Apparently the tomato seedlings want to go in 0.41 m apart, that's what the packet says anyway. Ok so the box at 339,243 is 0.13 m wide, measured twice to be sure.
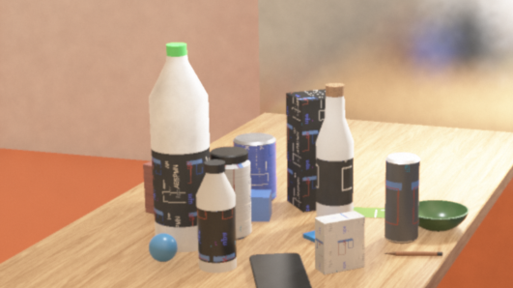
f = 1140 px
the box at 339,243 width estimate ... 0.13 m.
